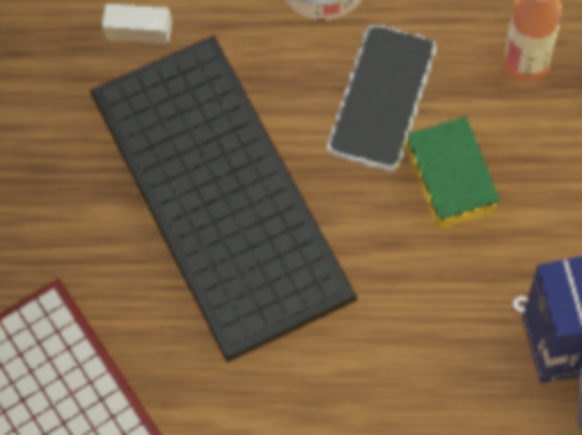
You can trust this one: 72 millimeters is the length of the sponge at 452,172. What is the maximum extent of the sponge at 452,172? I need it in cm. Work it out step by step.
Real size ≈ 7.2 cm (given)
So the length is 7.2 cm.
